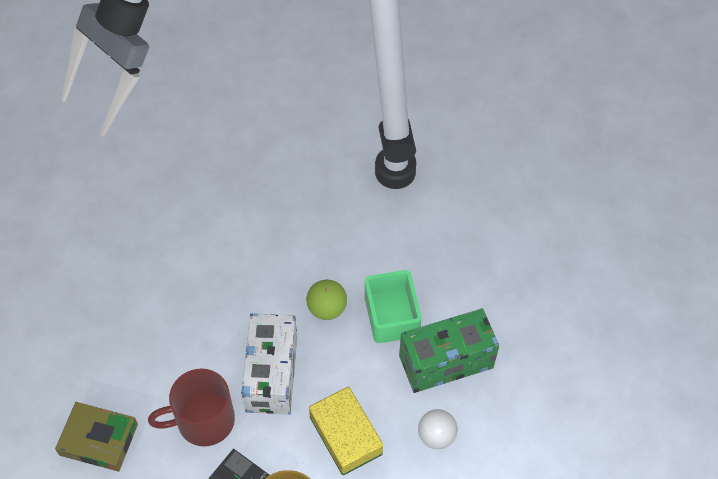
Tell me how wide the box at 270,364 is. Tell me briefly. My estimate is 7 cm.
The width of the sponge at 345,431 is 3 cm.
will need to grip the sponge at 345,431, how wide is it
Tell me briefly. 3 cm
